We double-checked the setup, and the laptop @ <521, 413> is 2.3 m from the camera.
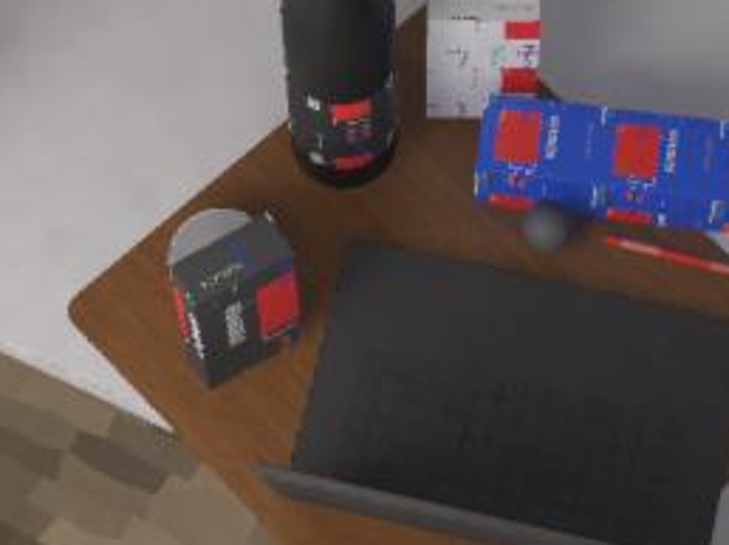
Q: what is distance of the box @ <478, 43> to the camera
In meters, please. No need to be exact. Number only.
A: 2.3
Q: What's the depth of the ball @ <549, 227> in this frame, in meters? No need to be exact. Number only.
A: 2.3
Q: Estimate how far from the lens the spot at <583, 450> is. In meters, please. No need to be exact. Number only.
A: 2.3
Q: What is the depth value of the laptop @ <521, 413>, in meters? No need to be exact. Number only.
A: 2.3
